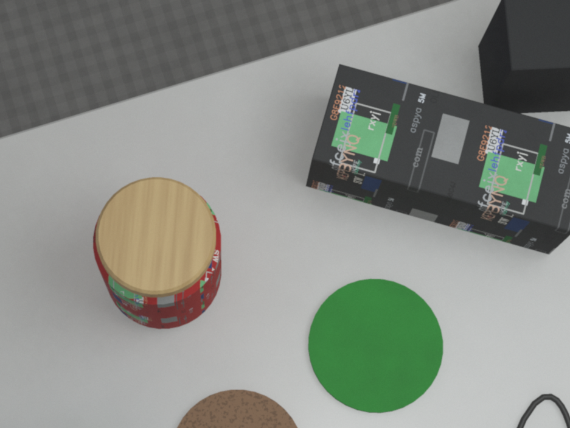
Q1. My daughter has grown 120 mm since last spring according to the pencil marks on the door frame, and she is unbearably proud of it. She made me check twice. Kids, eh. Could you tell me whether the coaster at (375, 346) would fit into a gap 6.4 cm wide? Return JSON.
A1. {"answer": false}

